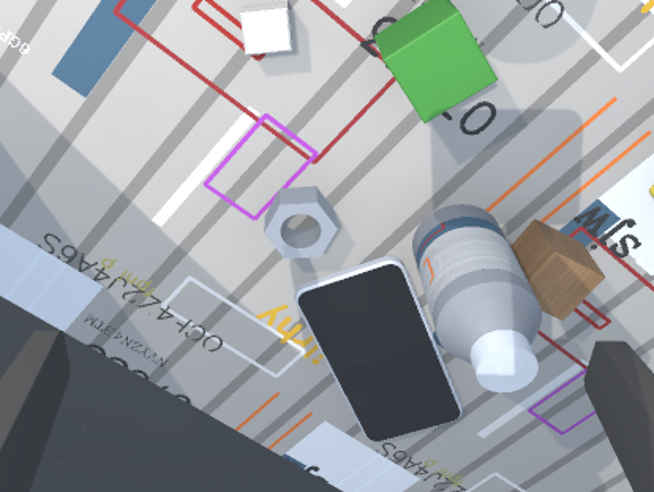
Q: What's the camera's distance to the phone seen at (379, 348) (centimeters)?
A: 47.7 cm
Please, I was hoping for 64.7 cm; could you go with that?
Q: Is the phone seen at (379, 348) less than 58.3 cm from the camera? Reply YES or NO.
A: YES
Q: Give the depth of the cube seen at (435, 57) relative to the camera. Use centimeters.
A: 32.9 cm
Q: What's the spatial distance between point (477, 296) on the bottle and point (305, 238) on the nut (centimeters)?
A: 11.5 cm
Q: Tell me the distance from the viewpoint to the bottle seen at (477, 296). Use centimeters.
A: 35.8 cm
